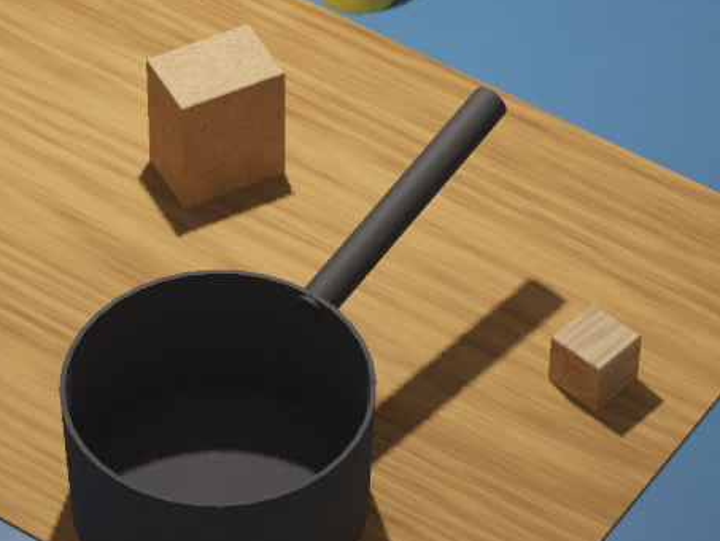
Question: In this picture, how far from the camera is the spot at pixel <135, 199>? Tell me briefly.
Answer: 2.25 m, roughly.

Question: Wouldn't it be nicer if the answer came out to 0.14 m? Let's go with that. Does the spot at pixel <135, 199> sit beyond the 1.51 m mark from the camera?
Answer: Yes.

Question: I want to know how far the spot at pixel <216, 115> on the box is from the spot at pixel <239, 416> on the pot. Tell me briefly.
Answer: Roughly 0.19 m in a straight line.

